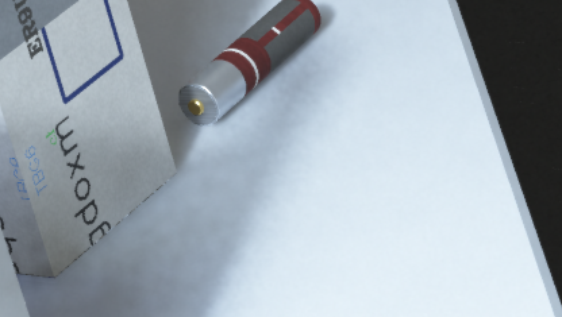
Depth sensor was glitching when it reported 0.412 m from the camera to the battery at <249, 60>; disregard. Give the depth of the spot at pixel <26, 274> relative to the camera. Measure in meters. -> ~0.583 m
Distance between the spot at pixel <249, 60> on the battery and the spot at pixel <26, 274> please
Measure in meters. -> ~0.08 m
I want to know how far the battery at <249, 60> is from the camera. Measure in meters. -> ~0.631 m
